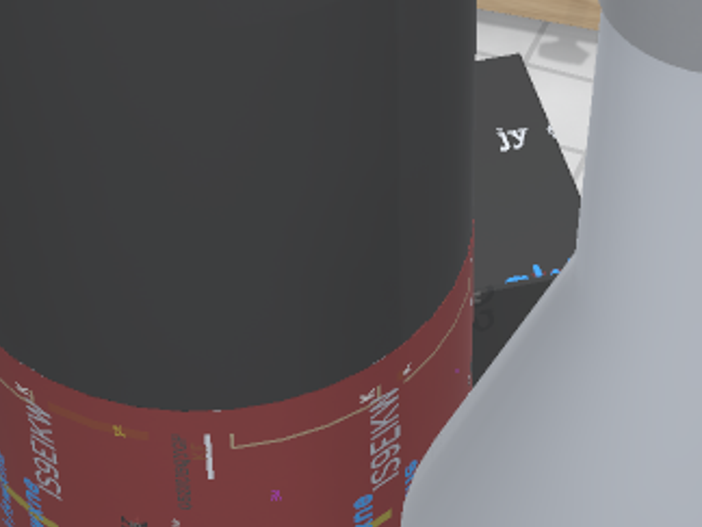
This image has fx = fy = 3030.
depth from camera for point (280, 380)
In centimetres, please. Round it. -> about 47 centimetres
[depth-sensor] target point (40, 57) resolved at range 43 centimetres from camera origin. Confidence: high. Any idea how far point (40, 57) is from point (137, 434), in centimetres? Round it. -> about 8 centimetres
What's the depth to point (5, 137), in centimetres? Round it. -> about 45 centimetres
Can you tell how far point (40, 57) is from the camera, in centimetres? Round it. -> 43 centimetres
